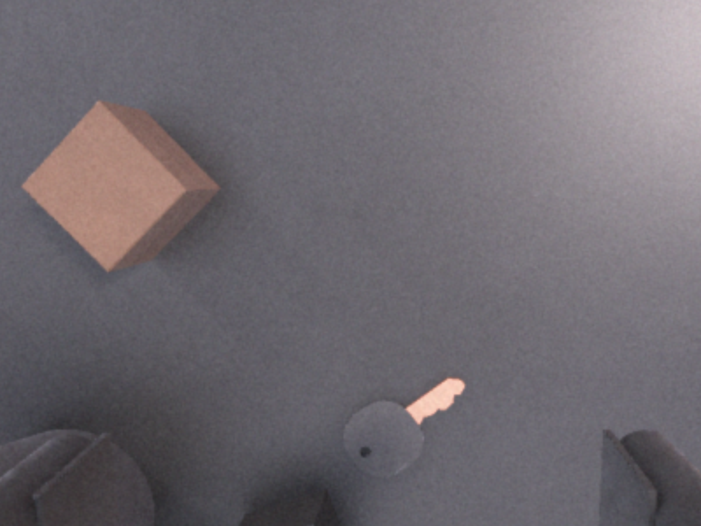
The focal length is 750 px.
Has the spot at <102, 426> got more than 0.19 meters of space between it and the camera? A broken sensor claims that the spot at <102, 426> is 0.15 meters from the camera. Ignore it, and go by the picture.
yes
